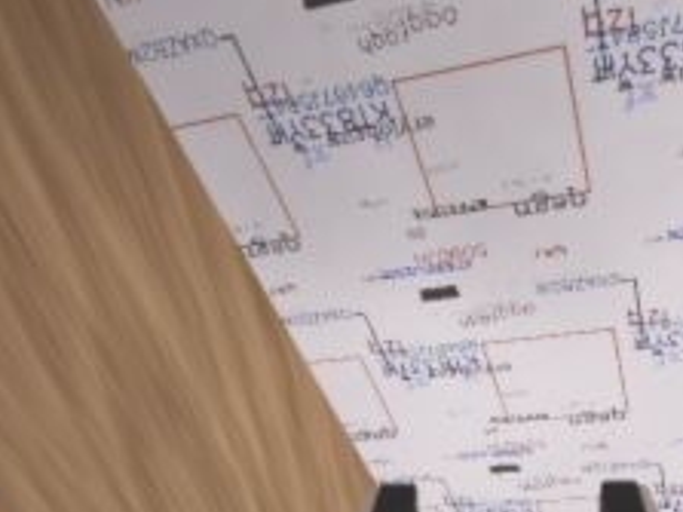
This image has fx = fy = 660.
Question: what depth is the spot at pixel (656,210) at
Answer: 15 centimetres

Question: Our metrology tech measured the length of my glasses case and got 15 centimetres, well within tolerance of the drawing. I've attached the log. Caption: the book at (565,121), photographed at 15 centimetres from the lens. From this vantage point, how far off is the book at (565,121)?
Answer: 15 centimetres

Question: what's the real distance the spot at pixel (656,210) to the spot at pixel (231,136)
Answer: 11 centimetres

